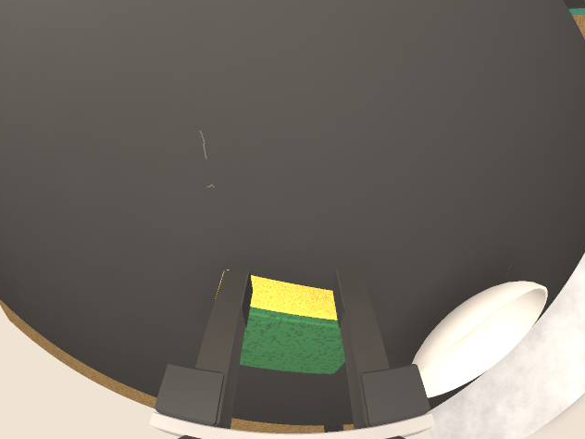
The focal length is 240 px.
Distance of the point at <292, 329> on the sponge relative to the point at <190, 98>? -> ~14 cm
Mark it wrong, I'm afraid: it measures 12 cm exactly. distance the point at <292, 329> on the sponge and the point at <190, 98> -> 12 cm
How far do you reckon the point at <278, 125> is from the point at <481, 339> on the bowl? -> ~29 cm
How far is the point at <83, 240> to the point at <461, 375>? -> ~38 cm
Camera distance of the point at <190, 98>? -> ~9 cm
